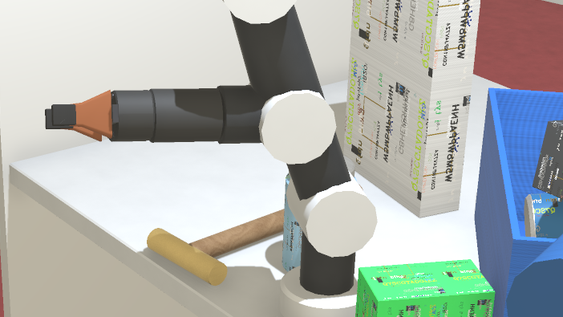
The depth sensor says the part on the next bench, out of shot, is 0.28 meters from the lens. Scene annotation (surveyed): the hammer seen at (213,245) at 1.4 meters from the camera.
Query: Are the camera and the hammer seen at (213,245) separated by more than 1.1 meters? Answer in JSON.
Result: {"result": true}
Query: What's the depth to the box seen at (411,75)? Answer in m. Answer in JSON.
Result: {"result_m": 1.49}
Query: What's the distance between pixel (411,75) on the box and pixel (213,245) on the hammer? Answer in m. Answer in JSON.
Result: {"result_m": 0.3}
